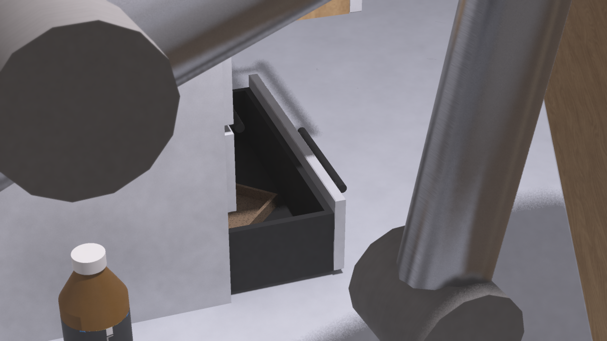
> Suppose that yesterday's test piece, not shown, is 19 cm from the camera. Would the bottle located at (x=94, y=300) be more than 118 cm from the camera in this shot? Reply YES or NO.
NO
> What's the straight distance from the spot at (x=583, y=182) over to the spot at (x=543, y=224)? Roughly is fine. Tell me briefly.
The distance is about 169 cm.
